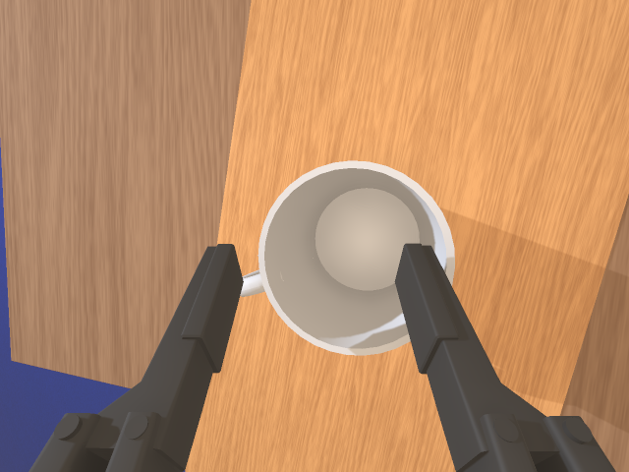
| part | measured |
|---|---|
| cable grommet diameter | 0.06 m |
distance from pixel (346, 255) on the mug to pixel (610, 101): 0.19 m
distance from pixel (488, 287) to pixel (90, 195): 0.357 m
